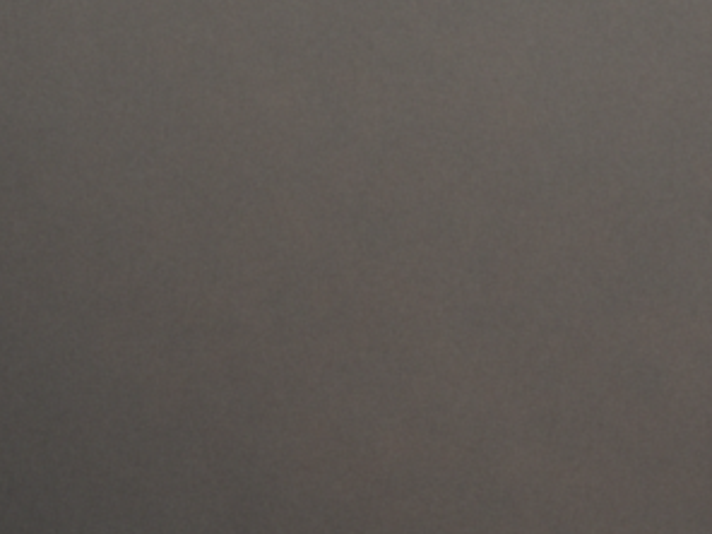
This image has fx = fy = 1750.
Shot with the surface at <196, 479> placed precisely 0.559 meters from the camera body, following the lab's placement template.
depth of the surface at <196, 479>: 0.559 meters
